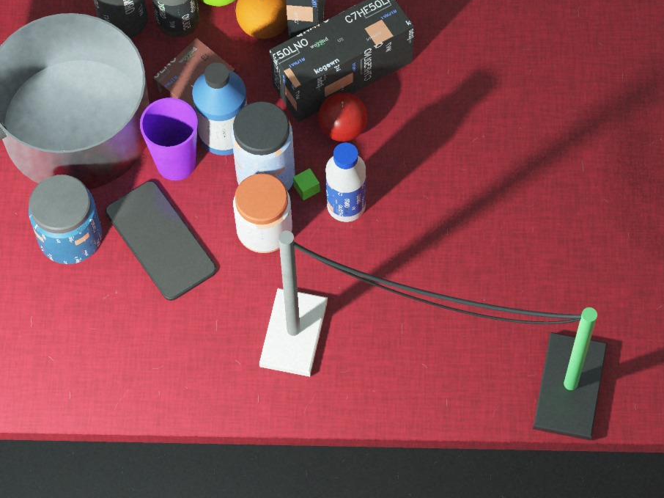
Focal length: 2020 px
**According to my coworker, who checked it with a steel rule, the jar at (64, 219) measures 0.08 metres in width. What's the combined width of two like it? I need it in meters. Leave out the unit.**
0.16

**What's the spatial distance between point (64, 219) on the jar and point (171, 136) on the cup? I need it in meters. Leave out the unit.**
0.21

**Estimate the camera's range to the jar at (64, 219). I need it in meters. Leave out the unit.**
2.52

